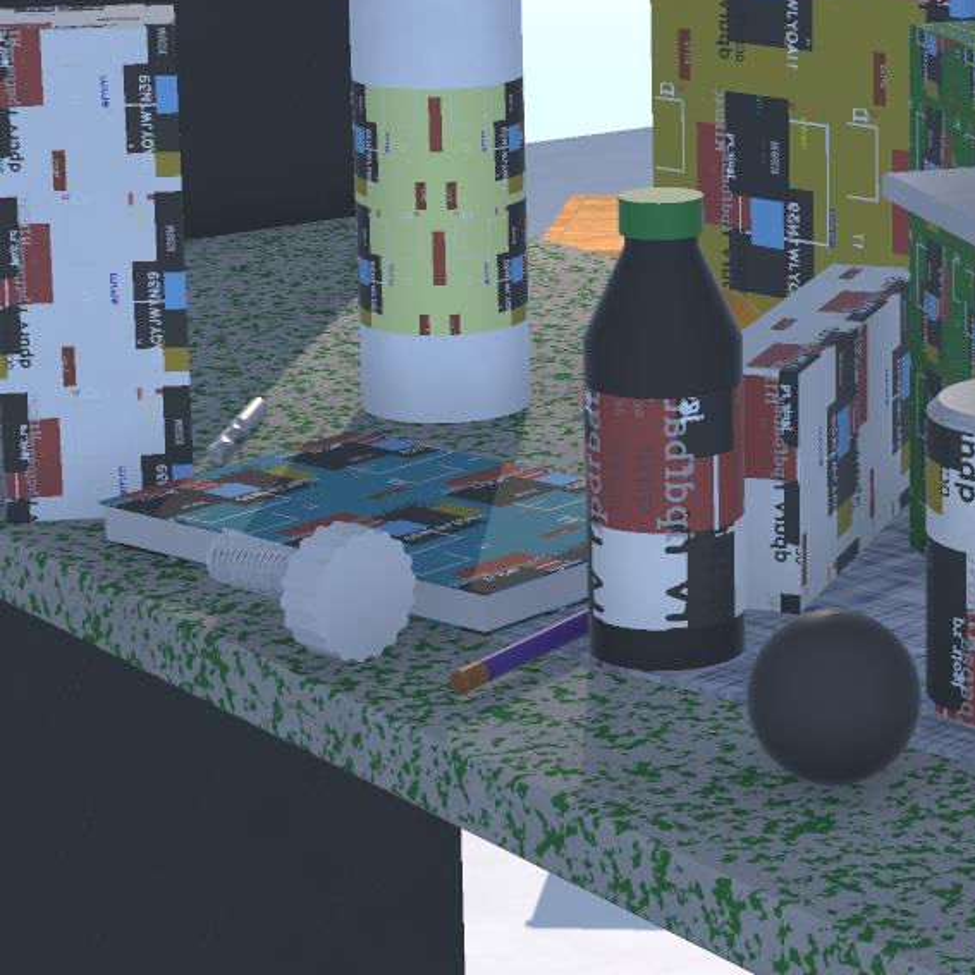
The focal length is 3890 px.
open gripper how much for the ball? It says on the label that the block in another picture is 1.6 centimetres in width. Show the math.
Distance ≈ 124.2 cm
Opposite edges: (772, 758), (895, 635)
Size in pixels = √((895 - 772)² + (758 - 635)²) = 174 px
Real size = distance · size in pixels / focal length = 124.2 · 174 / 3890 = 5.6 cm
